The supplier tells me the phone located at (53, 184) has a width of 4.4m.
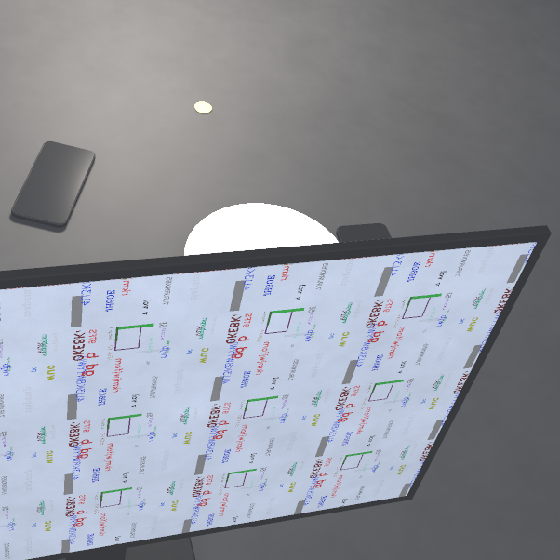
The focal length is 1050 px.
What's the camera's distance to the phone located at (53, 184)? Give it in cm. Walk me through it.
4.4m can't be right, so I'll go by the picture.
Actual size ≈ 7.4 cm
Endpoints: (29, 173), (78, 195)
Size in pixels = √((78 - 29)² + (195 - 173)²) = 54 px
Distance = focal length · actual size / size in pixels = 1050 · 7.4 / 54 = 143.9 cm
